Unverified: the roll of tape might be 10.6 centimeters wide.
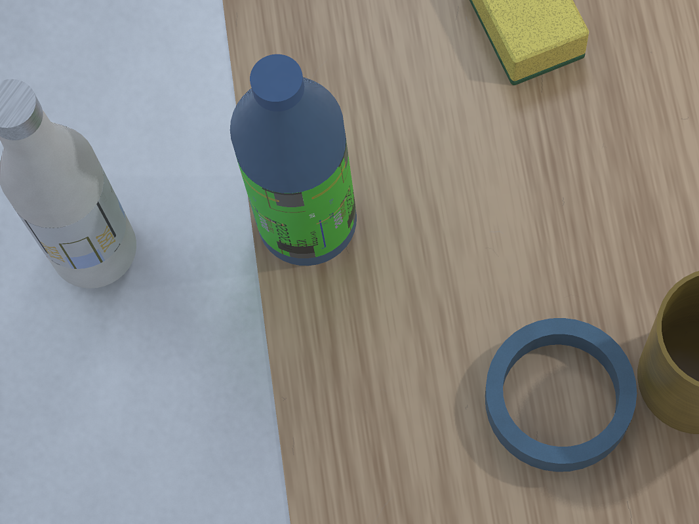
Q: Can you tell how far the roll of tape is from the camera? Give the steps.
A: Real size ≈ 9.8 cm
Opposite edges: (485, 395), (636, 395)
Size in the image = 636 - 485 = 151 px
Focal length ≈ 1630 px
Distance from the camera = focal length * real size / size in the image = 1630 * 9.8 / 151 = 105.8 cm
